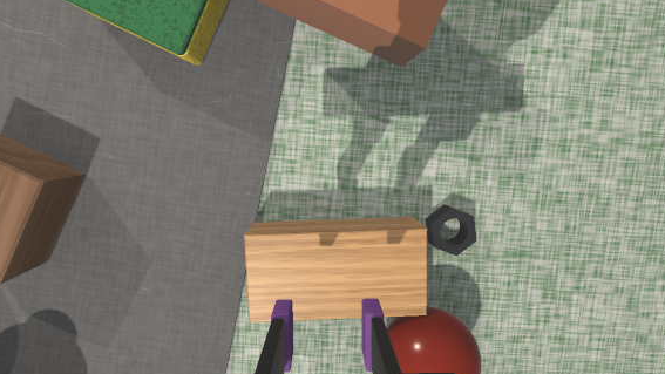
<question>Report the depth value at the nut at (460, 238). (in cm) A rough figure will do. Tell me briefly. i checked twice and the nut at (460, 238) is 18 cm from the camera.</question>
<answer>The nut at (460, 238) is at a depth of 18 cm.</answer>
